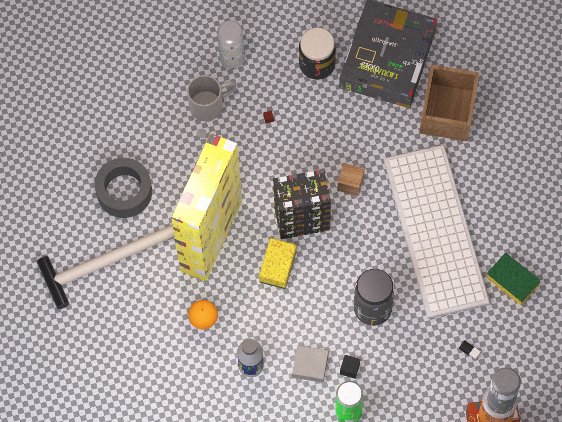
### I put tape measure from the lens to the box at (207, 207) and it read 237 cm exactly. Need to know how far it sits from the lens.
It's 237 cm away.

